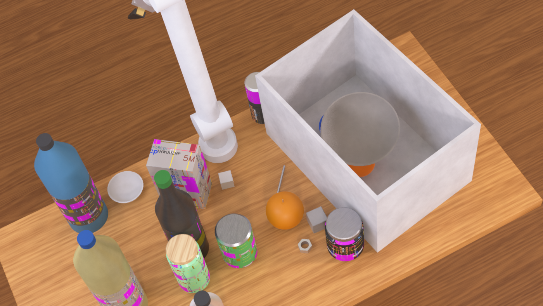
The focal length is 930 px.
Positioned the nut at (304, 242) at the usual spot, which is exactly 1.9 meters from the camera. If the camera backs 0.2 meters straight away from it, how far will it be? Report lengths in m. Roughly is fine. Going by the figure you gave, it's 2.1 meters.
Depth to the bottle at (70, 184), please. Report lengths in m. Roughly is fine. The distance between the lens and the bottle at (70, 184) is 1.8 meters.
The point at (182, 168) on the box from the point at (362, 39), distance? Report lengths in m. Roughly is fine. The vector from the point at (182, 168) on the box to the point at (362, 39) has a length of 0.5 meters.
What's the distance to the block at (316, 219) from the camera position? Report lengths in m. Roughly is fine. The distance between the lens and the block at (316, 219) is 1.9 meters.
